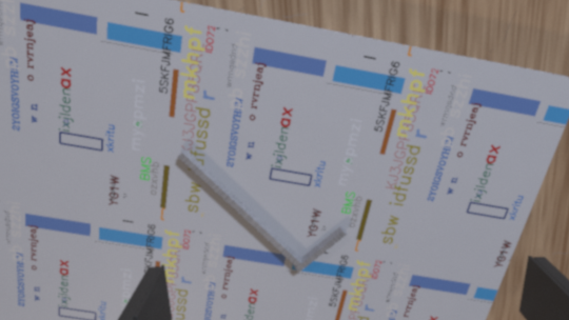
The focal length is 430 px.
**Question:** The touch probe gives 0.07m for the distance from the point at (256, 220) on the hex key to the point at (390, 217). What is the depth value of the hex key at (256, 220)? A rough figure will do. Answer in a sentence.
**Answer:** Along the camera's viewing axis, the hex key at (256, 220) is 0.22m out.

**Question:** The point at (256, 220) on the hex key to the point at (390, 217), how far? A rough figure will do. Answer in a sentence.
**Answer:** From the point at (256, 220) on the hex key to the point at (390, 217) it is 0.07m.

